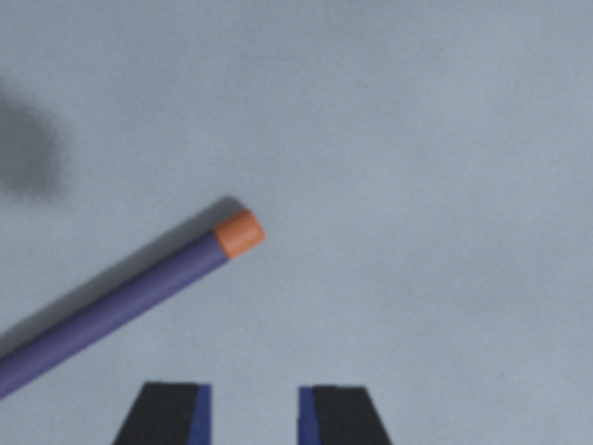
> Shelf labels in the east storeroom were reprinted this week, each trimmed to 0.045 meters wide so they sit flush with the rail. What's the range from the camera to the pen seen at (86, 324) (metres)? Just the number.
0.213
